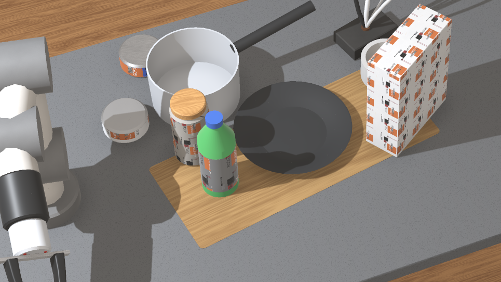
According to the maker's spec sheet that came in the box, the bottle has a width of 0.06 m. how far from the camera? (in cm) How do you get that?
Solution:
True size ≈ 6.0 cm (from the question)
Opposite edges: (198, 155), (236, 152)
Size in the image = √((236 - 198)² + (155 - 152)²) = 38 px
Focal length ≈ 1520 px
Distance from the camera = focal length × true size / size in the image = 1520 × 6.0 / 38 = 240.0 cm
